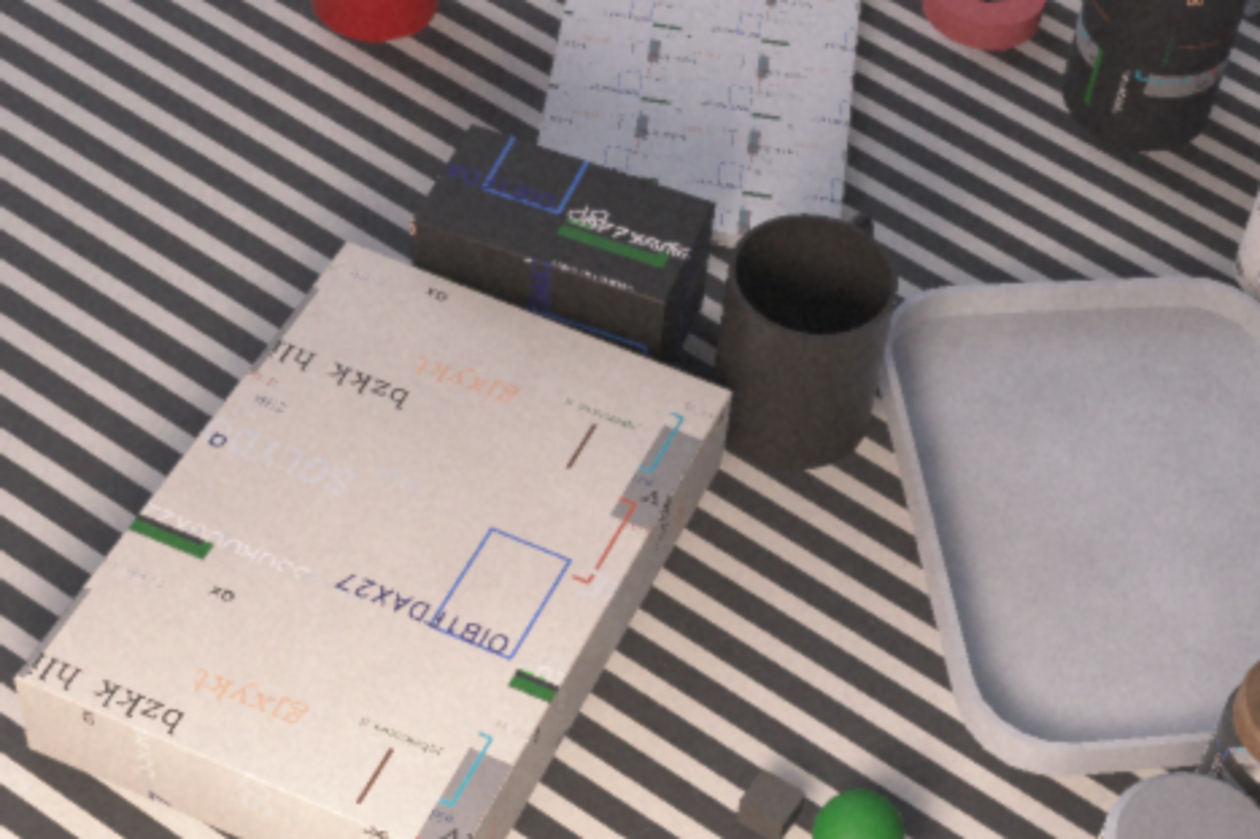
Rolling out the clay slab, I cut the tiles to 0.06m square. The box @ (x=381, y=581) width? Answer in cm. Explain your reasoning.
Depth ≈ 111.8 cm
Edge pixels: (184, 457), (589, 689)
Apparent size = √((589 - 184)² + (689 - 457)²) = 467 px
Focal length ≈ 2570 px
Physical size = depth × apparent size / focal length = 111.8 × 467 / 2570 = 20.3 cm
